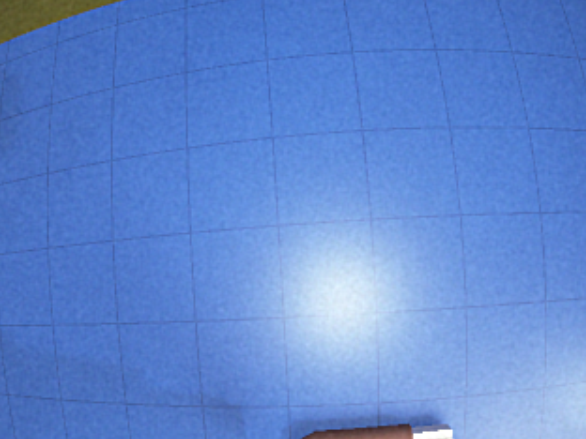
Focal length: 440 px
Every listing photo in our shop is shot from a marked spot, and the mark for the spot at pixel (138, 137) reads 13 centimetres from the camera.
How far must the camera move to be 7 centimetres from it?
It works out to 6 centimetres.
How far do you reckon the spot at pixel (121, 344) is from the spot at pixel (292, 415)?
It comes to 5.6 centimetres.
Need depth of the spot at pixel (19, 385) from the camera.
The camera is 12.5 centimetres from the spot at pixel (19, 385).
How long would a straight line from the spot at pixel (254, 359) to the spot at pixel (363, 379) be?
I get 3.1 centimetres.
